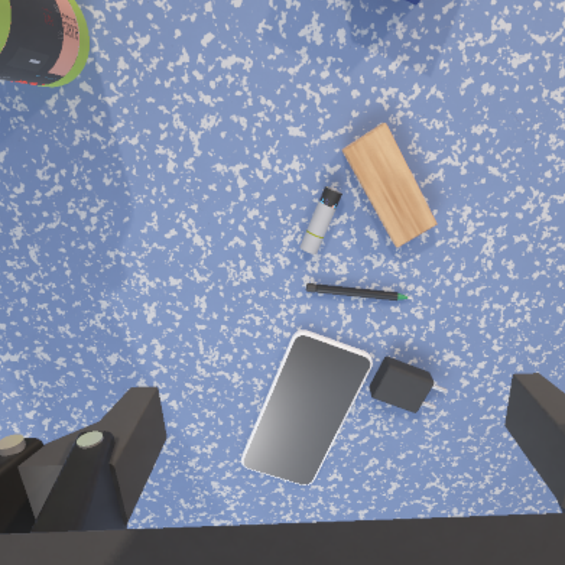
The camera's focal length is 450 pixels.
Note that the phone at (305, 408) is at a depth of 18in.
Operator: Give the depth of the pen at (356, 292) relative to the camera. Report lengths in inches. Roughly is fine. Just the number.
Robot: 16
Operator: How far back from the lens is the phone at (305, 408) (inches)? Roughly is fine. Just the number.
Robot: 18
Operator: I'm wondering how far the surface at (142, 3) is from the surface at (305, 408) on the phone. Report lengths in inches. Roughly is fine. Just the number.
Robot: 15
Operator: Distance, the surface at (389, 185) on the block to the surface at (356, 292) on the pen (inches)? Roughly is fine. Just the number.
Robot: 4
